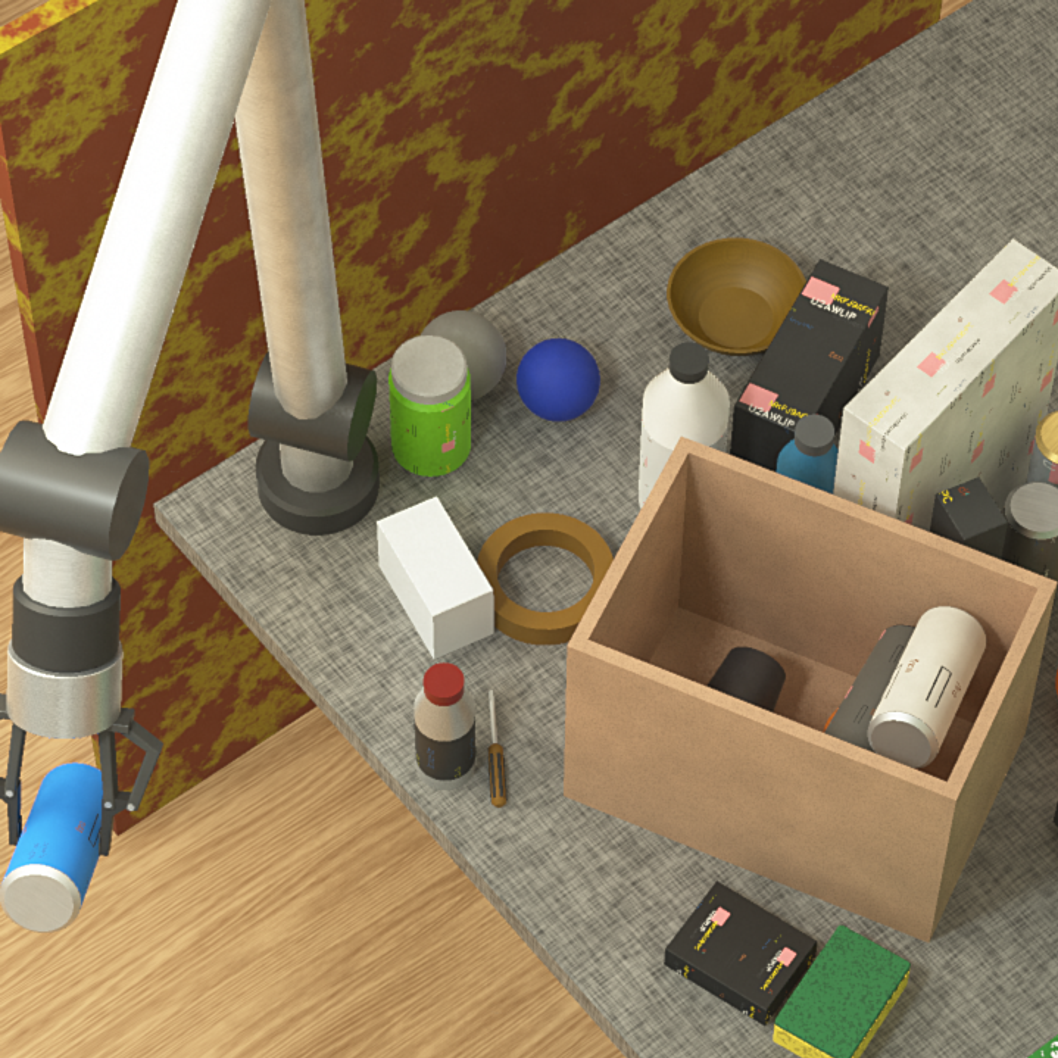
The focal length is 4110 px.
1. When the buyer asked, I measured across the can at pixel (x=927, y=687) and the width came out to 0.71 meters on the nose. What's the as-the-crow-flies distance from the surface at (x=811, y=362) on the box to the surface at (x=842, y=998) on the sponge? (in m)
0.53 meters
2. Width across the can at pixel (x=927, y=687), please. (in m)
It looks closer to 0.05 meters, so I'd double-check that 0.71 meters.
